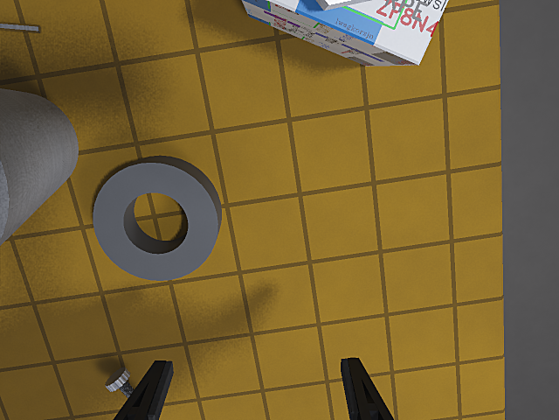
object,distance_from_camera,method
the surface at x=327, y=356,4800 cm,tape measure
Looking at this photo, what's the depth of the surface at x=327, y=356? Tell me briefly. It looks closer to 27.7 cm, so I'd double-check that 4800 cm.
